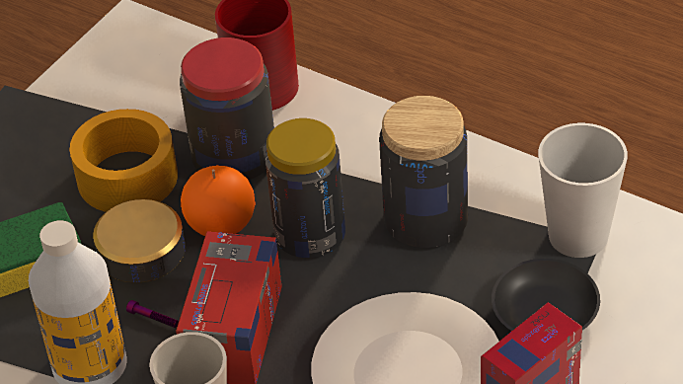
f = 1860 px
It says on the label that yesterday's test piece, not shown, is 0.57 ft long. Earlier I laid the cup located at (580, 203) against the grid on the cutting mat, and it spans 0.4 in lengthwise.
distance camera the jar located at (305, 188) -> About 5.7 ft.
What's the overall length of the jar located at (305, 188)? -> Roughly 0.5 ft.
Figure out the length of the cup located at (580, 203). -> Roughly 0.4 ft. The 0.4 in figure must have the wrong number or unit.
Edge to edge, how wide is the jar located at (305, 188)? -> 0.2 ft wide.
